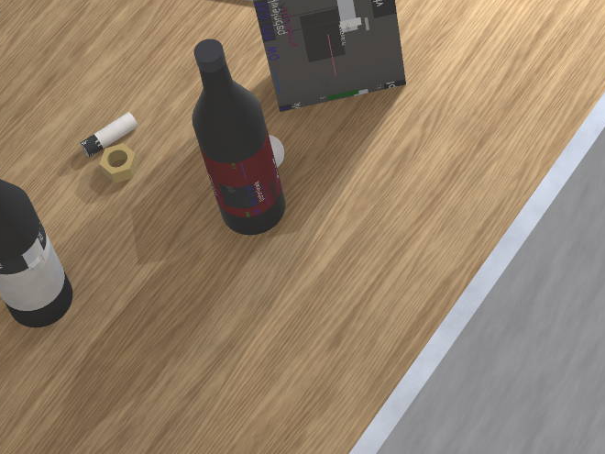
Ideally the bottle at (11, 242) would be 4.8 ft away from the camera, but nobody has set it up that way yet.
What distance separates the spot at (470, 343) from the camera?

The spot at (470, 343) sits about 5.3 ft away.

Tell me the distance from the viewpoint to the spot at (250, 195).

The depth is 6.3 ft.

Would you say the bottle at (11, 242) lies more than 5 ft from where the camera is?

yes

